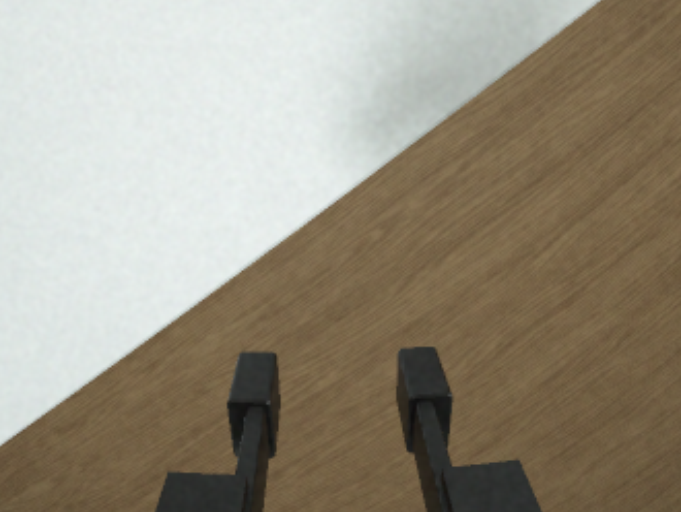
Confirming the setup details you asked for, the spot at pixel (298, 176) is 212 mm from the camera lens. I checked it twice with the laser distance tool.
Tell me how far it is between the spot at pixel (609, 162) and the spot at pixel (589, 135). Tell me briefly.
64 mm
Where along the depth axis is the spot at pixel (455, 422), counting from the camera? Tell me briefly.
It's 1091 mm away.
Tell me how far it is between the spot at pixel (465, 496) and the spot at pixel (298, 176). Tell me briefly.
It comes to 157 mm.
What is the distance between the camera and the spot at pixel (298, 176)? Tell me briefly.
According to the information above, 212 mm.
